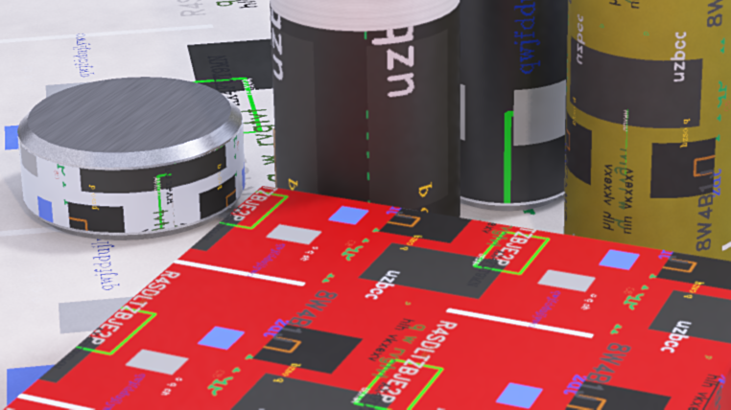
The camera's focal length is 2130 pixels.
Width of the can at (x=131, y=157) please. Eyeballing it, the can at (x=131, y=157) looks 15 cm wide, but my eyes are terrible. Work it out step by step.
Distance ≈ 79.7 cm
Opposite edges: (20, 167), (244, 149)
Span in the image = √((244 − 20)² + (167 − 149)²) = 225 px
True span = distance × span in the image ÷ focal length = 79.7 × 225 ÷ 2130 = 8.4 cm
